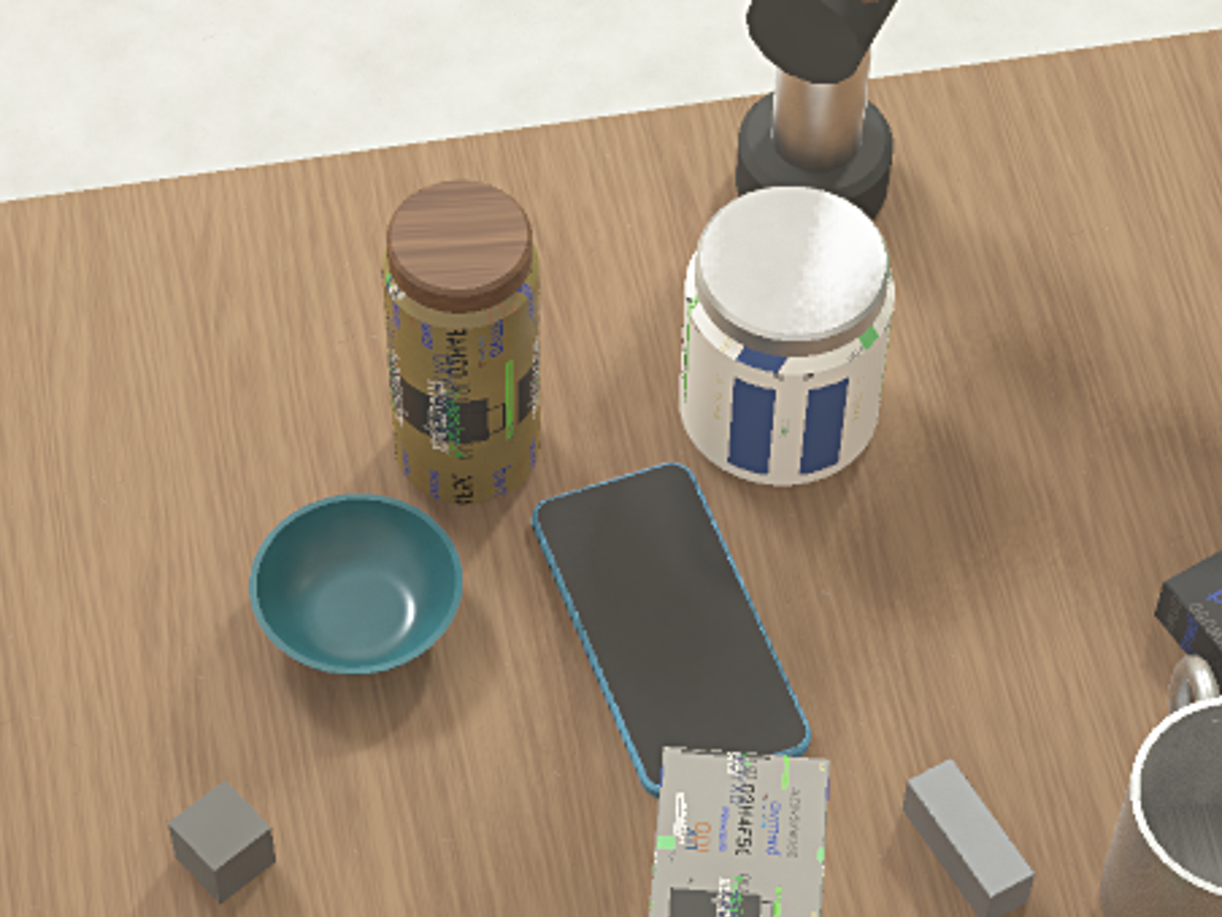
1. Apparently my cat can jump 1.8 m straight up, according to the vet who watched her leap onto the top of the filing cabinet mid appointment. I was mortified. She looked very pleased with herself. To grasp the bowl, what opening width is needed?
Just about 0.09 m.
